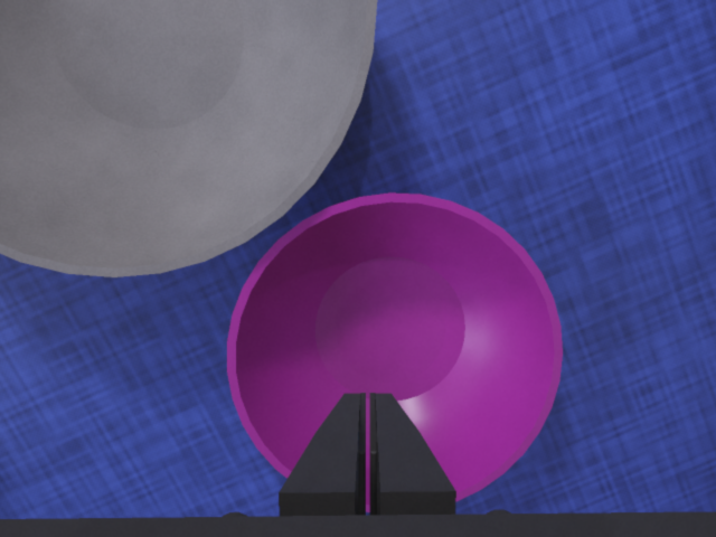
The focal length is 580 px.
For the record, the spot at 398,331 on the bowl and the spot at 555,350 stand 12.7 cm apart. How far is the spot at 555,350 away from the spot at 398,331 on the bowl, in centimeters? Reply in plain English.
Taking depth into account, the spot at 398,331 on the bowl and the spot at 555,350 are 12.7 cm apart.

